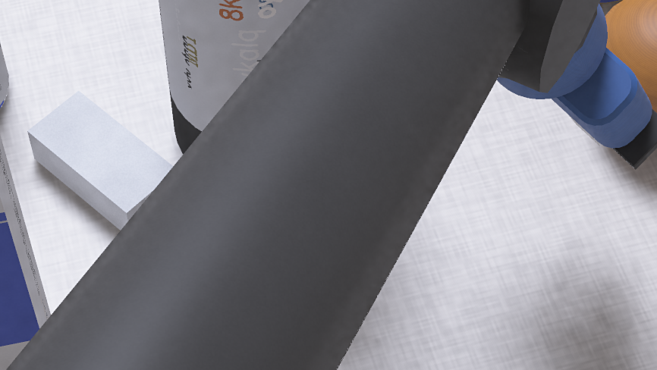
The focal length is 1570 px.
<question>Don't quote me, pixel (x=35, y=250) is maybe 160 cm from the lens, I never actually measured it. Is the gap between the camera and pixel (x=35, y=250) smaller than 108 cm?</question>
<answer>yes</answer>
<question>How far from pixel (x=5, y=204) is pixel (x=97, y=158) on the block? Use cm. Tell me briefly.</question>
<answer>Looks like 26 cm.</answer>
